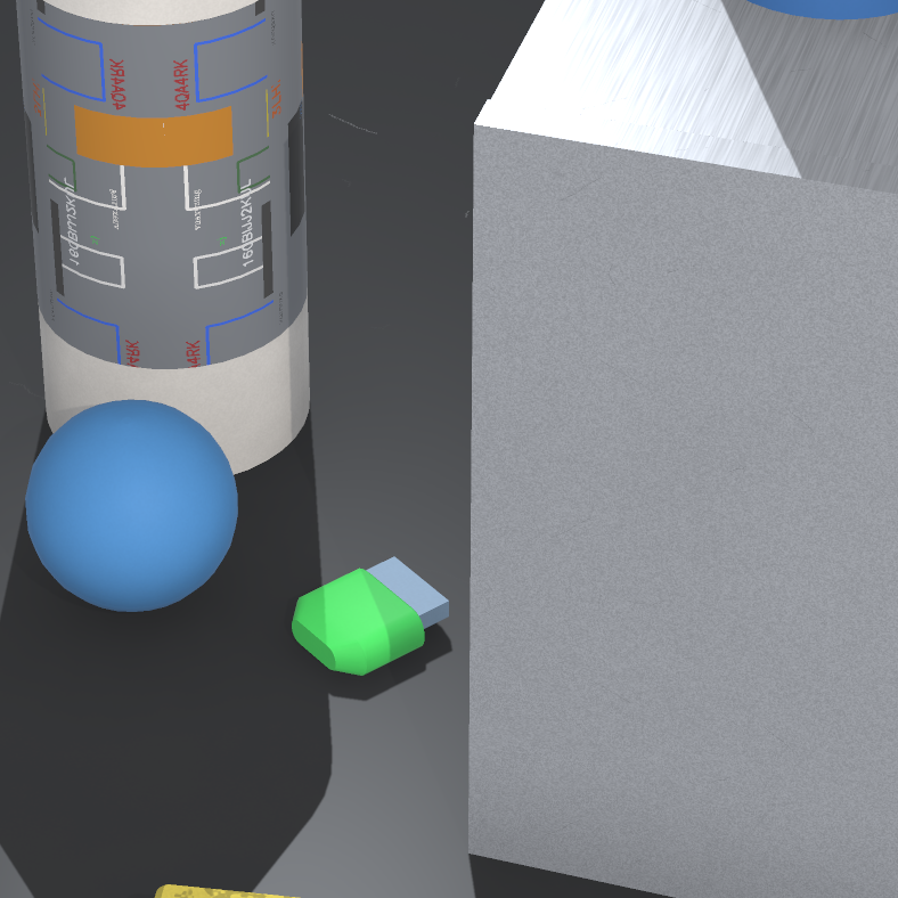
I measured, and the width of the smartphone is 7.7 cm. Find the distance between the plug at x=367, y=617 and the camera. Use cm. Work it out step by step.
Actual size ≈ 3.9 cm
Edges: (305, 649), (431, 586)
Apparent size = √((431 − 305)² + (649 − 586)²) = 141 px
Focal length ≈ 4050 px
Distance = focal length × actual size / apparent size = 4050 × 3.9 / 141 = 112.0 cm
